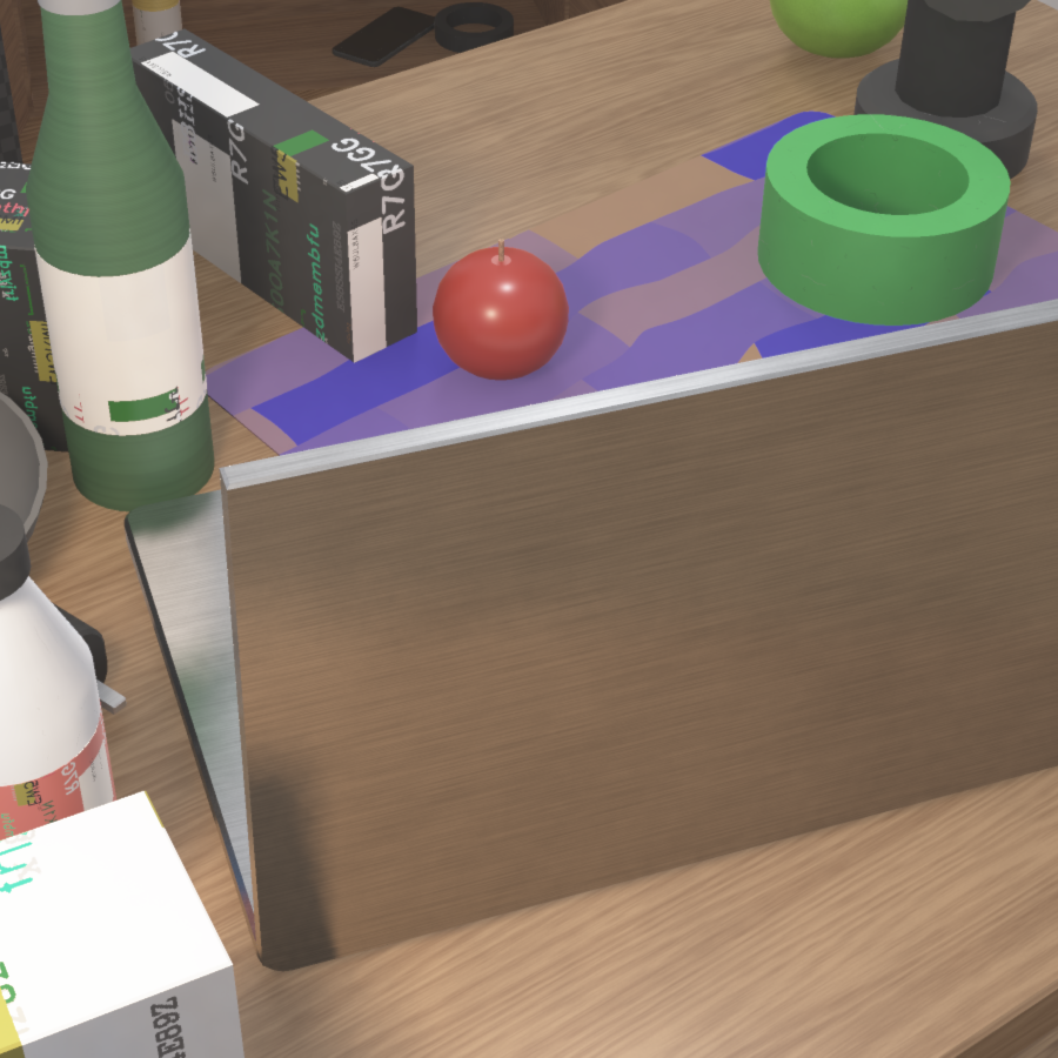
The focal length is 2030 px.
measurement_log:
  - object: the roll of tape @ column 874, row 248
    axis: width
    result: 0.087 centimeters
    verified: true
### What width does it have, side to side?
Roughly 11 centimeters. The 0.087 centimeters figure must have the wrong number or unit.

